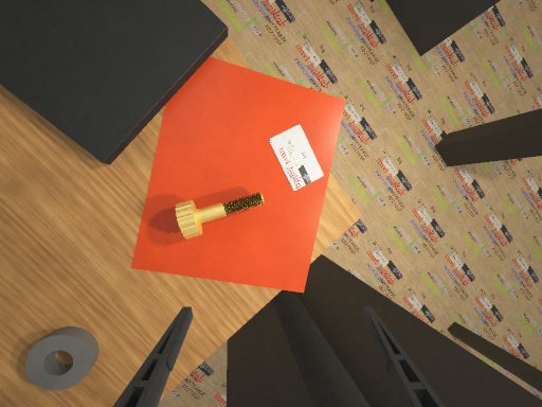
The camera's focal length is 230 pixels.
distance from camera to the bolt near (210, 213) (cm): 30
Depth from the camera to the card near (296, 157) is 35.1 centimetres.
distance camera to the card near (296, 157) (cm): 35.1
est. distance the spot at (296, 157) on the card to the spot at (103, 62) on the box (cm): 27.1
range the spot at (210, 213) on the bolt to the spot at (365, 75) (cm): 140.9
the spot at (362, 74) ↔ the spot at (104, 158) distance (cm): 143.4
